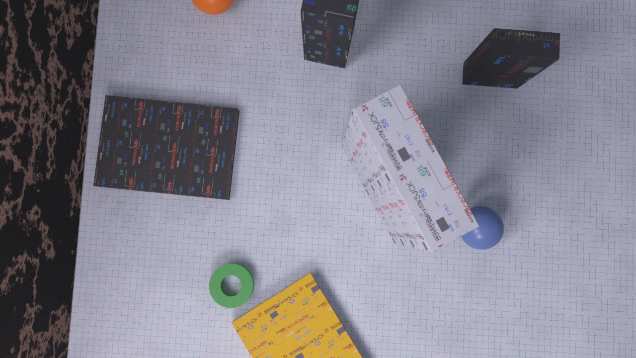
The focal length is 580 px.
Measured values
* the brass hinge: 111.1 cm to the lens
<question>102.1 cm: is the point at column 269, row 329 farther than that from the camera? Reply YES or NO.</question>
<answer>NO.</answer>
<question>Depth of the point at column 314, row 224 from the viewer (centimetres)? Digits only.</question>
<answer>91.5</answer>
